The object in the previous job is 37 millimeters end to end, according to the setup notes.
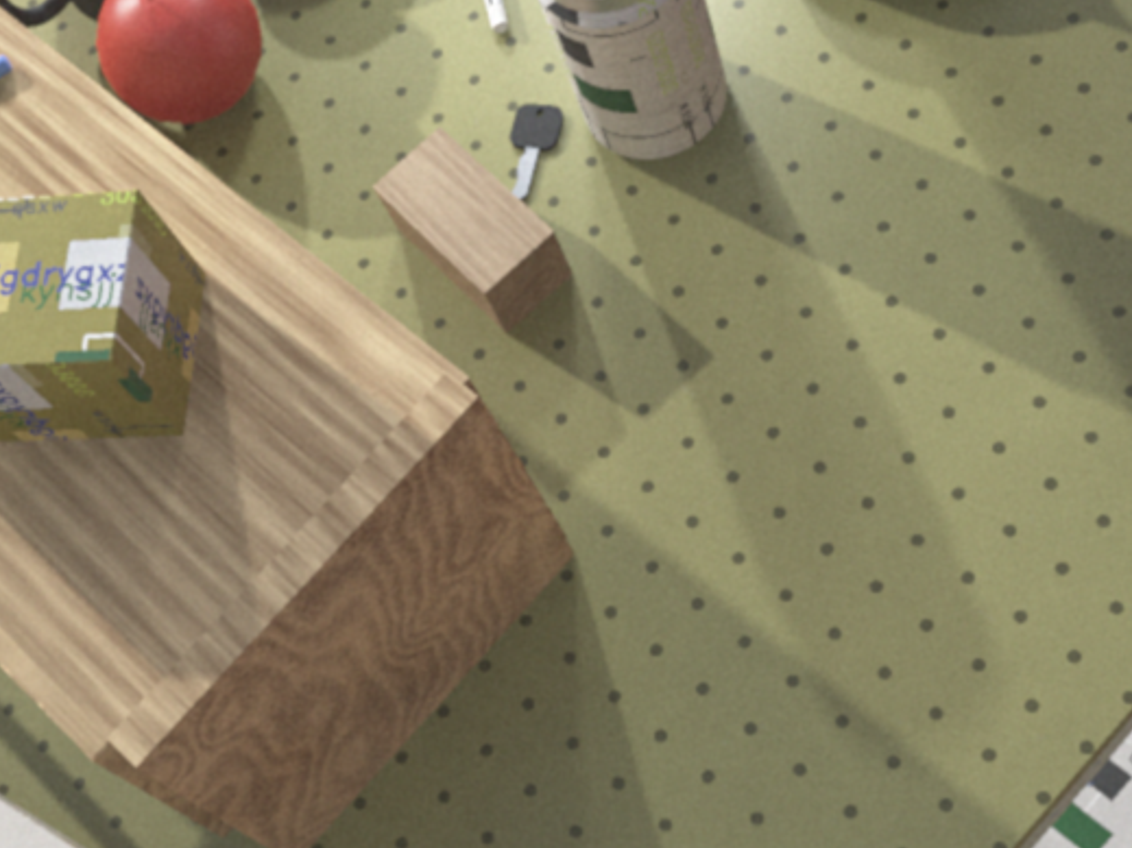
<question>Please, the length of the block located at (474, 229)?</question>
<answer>about 90 millimeters</answer>
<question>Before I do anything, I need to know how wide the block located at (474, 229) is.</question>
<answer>about 47 millimeters</answer>
